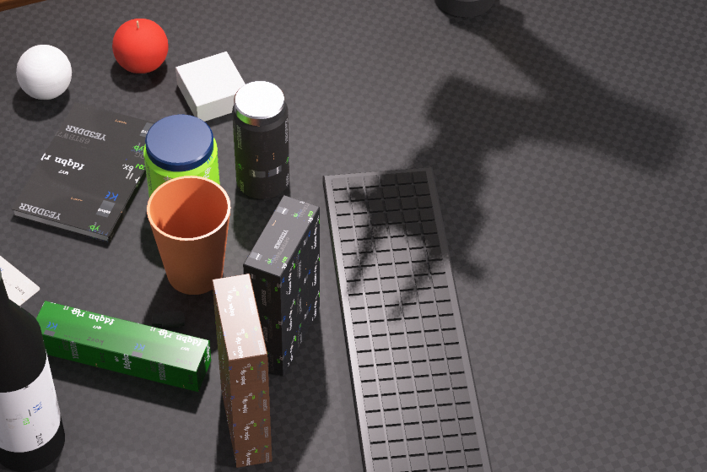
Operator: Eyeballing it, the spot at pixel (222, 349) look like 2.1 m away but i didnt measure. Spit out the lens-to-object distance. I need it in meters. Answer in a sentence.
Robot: It's roughly 1.6 m from the lens.
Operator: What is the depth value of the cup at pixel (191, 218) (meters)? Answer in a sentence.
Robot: I'd estimate 1.81 m.
